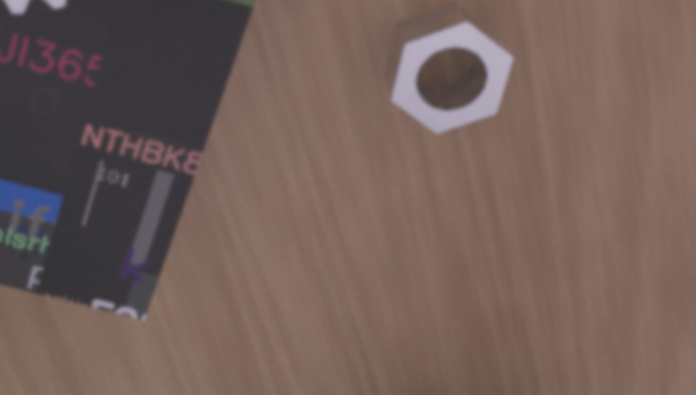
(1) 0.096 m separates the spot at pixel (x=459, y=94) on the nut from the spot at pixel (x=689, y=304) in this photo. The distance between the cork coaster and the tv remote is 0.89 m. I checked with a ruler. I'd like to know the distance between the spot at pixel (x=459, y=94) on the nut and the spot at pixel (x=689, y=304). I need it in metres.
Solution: You said it's 0.096 meters.
